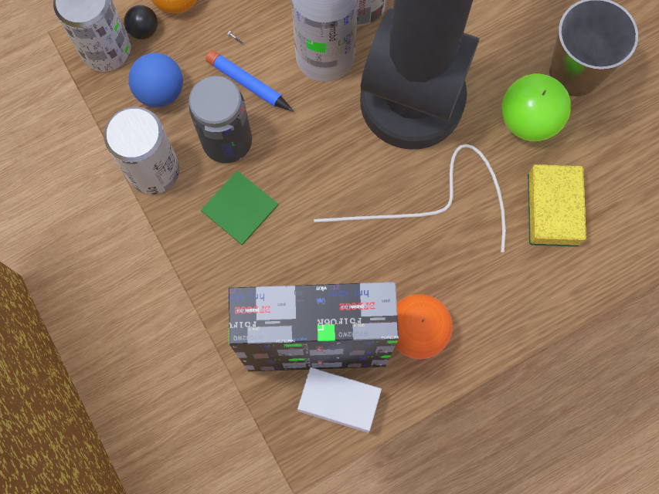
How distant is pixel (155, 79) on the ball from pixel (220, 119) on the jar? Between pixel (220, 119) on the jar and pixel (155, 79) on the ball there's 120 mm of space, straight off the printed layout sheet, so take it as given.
120 mm
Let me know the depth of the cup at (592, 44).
about 1002 mm
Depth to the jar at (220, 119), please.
about 881 mm
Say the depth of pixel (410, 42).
about 811 mm
